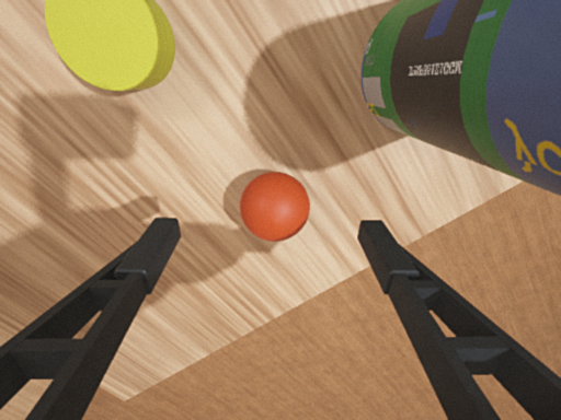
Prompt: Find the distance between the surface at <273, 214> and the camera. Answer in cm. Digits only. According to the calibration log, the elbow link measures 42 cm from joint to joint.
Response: 13.4

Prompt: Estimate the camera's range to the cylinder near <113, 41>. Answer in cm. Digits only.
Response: 11.4

